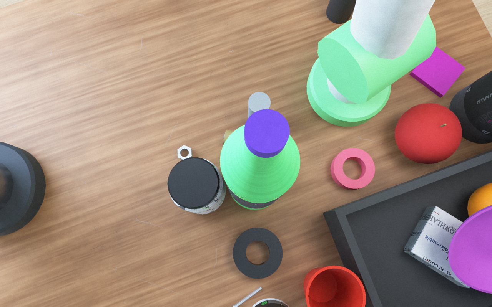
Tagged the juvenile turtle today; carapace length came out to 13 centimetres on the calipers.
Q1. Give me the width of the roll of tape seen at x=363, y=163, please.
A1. Approx. 6.1 centimetres

